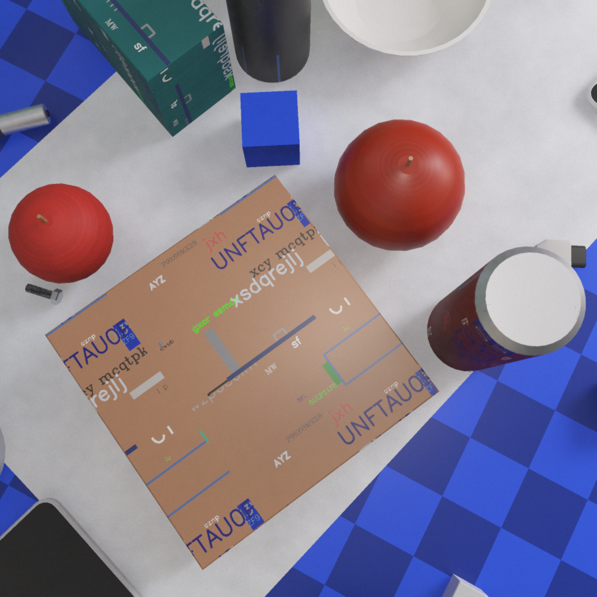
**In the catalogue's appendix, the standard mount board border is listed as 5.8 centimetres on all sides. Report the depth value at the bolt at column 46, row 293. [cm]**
Around 45.2 centimetres.

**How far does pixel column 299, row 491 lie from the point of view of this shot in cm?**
It's roughly 38.1 centimetres from the lens.

